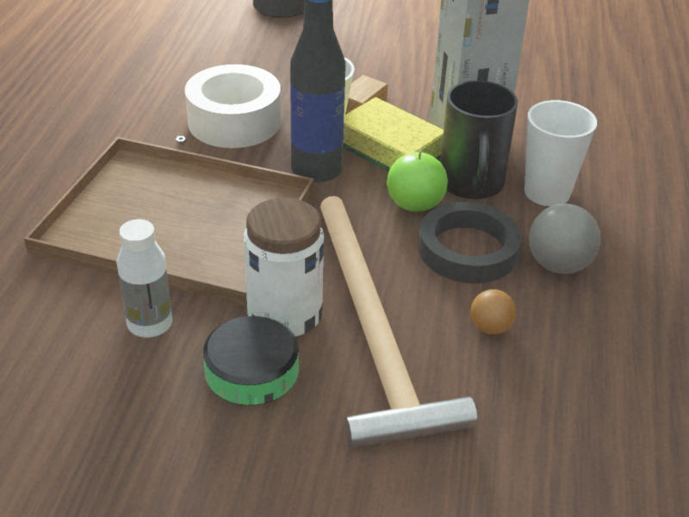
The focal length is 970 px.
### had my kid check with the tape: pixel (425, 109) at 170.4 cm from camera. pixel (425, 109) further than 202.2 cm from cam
No

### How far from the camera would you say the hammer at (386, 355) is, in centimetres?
120.1 cm

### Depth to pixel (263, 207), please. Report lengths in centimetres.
120.8 cm

